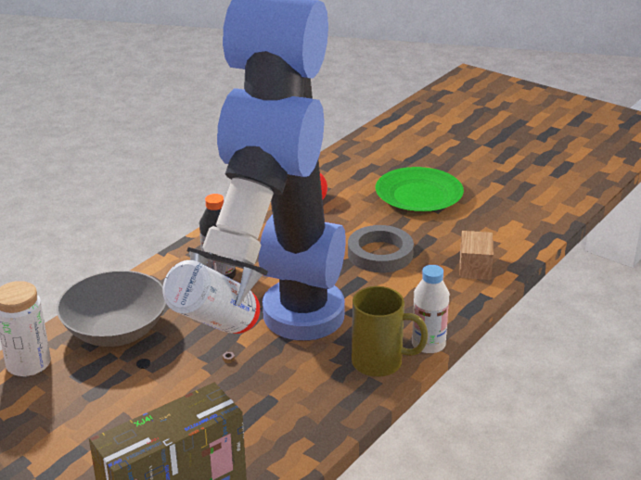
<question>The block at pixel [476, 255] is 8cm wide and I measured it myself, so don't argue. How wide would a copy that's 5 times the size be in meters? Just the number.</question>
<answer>0.4</answer>
